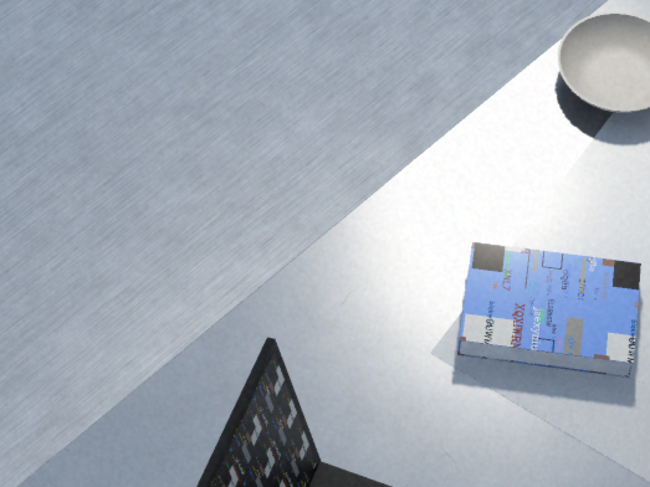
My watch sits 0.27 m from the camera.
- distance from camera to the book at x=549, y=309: 2.37 m.
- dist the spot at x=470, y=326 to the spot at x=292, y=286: 0.19 m.
